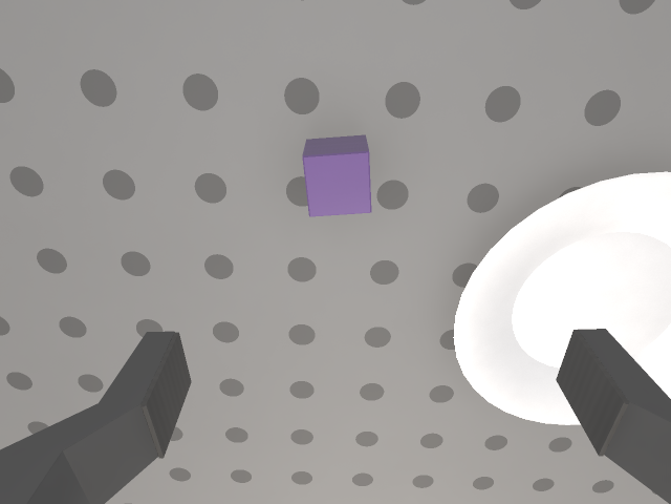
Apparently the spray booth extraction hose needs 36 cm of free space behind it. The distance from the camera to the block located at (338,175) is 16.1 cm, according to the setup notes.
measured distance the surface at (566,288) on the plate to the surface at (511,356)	4.5 cm
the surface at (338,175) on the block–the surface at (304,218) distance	4 cm
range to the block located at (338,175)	16.1 cm
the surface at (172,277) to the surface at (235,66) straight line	10.2 cm
